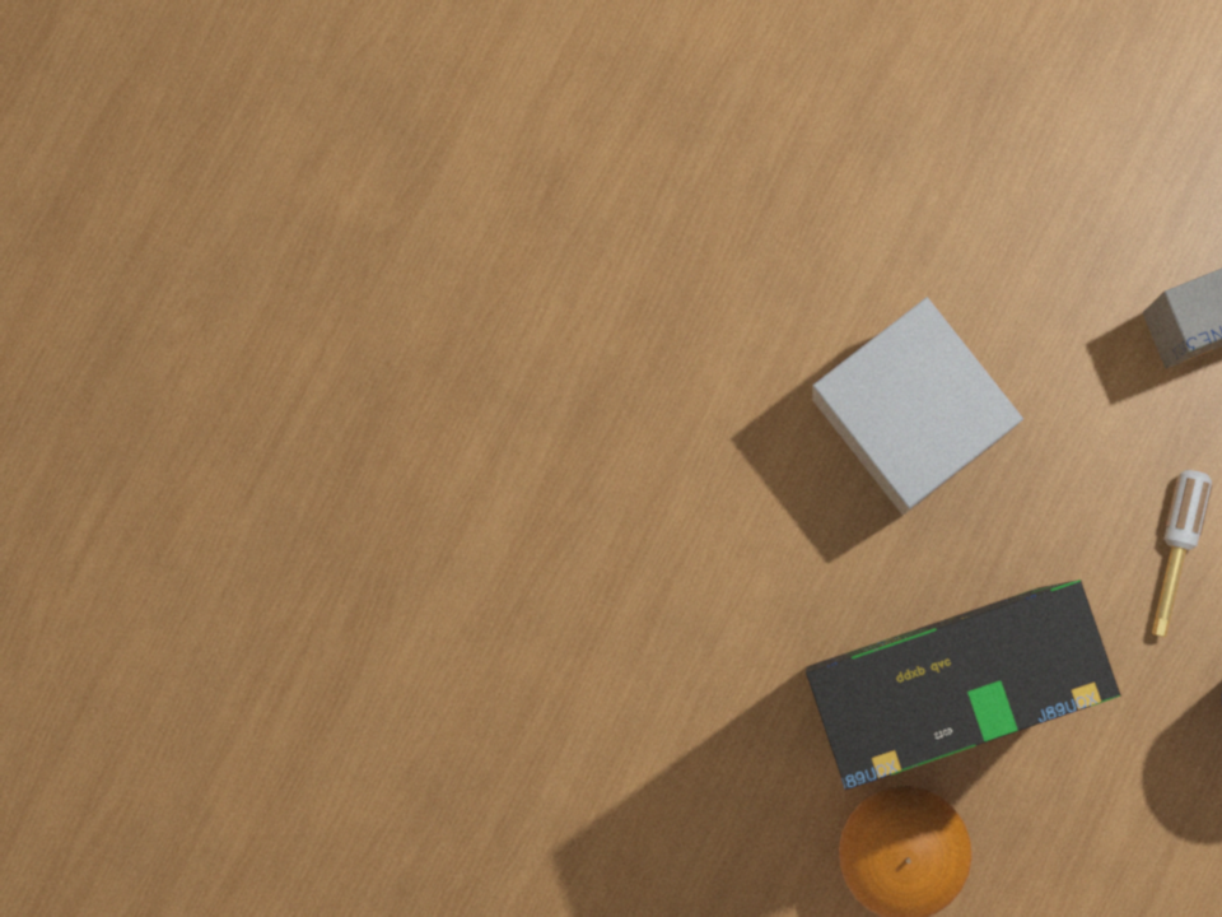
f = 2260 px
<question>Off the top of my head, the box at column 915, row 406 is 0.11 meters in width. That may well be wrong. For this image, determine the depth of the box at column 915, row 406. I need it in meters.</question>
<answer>roughly 1.26 meters</answer>
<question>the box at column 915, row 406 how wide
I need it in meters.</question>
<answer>roughly 0.09 meters</answer>
